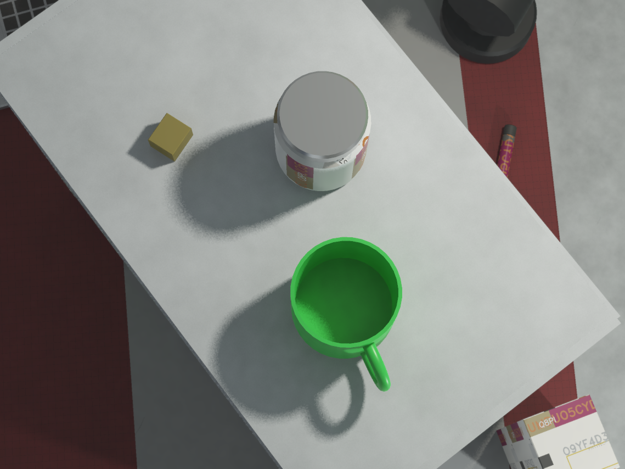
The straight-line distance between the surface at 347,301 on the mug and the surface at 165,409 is 530mm.
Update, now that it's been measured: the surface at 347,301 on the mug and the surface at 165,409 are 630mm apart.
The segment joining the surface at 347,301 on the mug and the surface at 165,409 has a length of 630mm.
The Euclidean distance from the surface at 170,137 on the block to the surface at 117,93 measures 82mm.
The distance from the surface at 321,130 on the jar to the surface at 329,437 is 296mm.
